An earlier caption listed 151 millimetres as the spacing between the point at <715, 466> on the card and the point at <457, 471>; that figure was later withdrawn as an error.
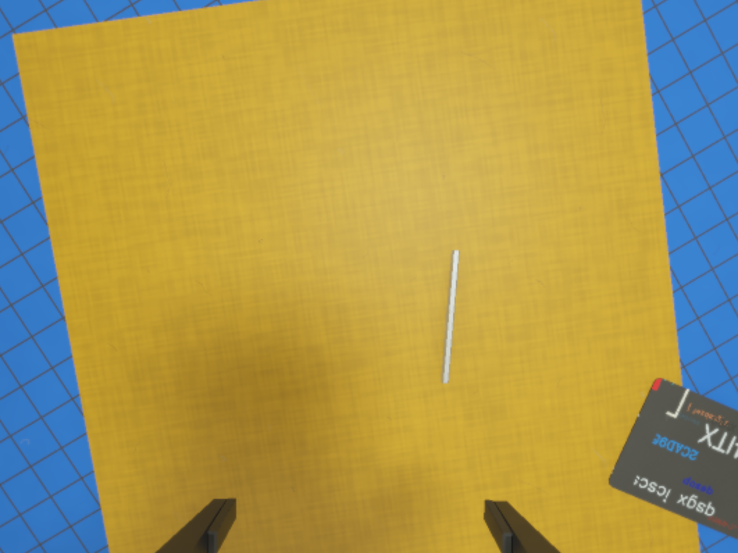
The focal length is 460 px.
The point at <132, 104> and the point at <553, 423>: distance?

229 millimetres

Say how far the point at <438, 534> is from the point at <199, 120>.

210 millimetres

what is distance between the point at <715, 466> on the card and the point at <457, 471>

116 millimetres

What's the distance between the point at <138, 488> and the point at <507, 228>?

199 millimetres

